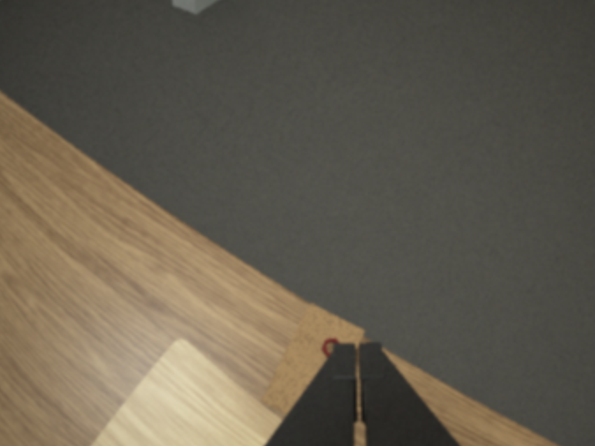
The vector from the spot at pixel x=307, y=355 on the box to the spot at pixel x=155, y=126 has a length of 141.4cm.
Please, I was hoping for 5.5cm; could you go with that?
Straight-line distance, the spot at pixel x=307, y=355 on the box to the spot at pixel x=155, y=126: 141.4cm.
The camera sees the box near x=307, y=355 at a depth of 27cm.
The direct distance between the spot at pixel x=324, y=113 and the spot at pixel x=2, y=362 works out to 144.1cm.
